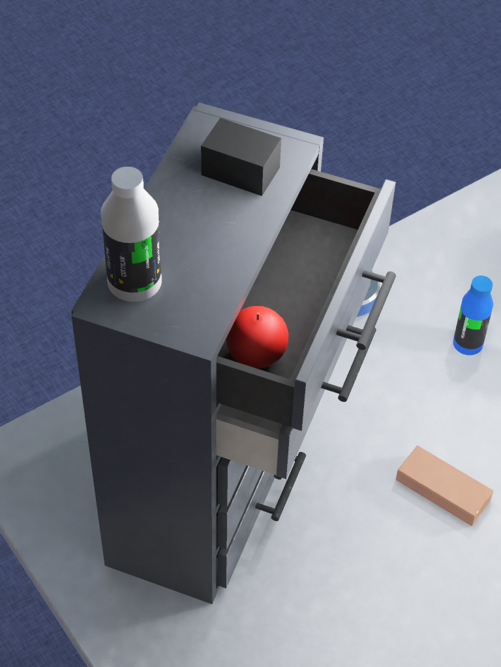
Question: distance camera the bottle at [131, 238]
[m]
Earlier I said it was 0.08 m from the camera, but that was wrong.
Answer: 1.35

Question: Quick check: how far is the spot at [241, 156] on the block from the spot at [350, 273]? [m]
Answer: 0.17

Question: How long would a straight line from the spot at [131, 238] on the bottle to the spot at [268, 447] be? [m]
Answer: 0.3

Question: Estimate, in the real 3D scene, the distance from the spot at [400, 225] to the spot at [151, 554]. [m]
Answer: 0.75

